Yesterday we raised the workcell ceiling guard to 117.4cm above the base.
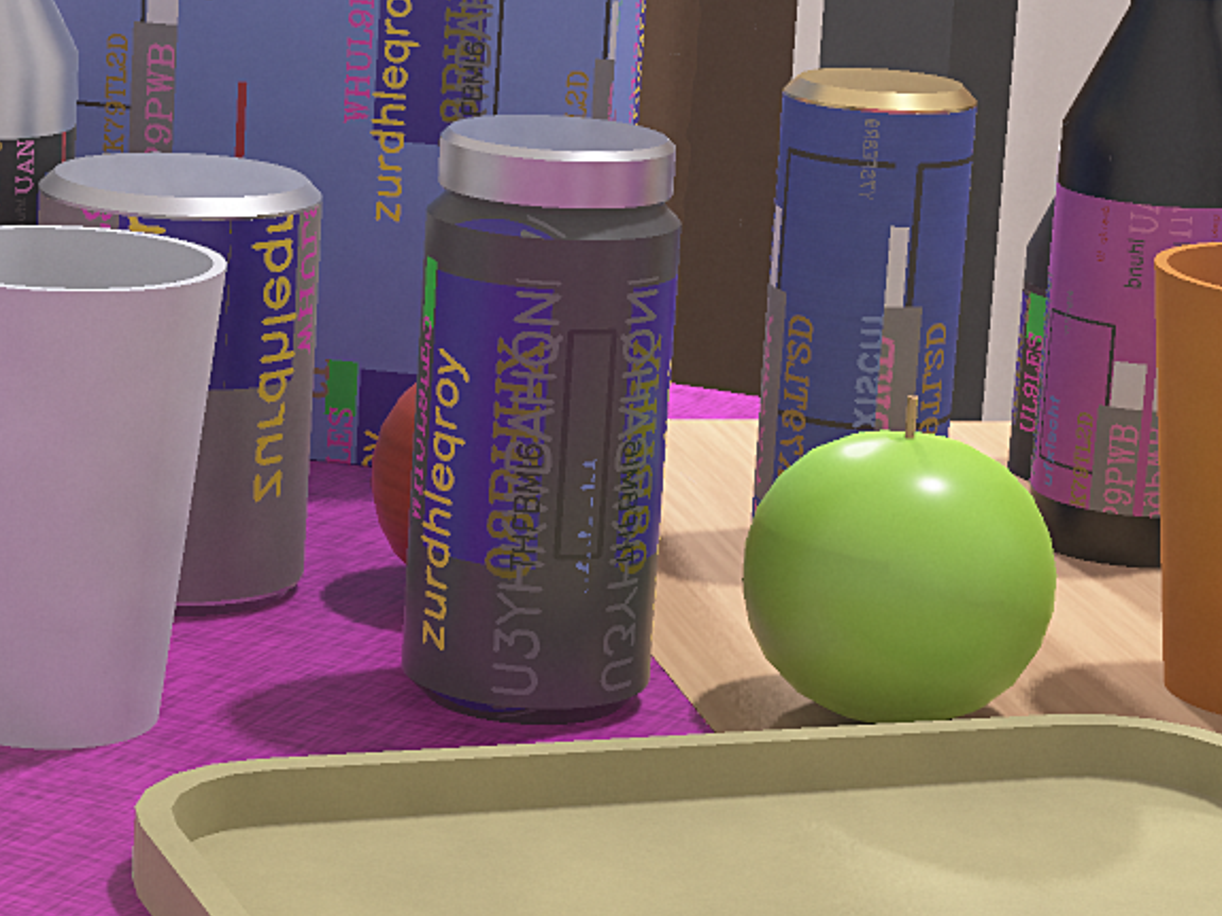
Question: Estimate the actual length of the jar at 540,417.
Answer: It measures roughly 14.5cm.

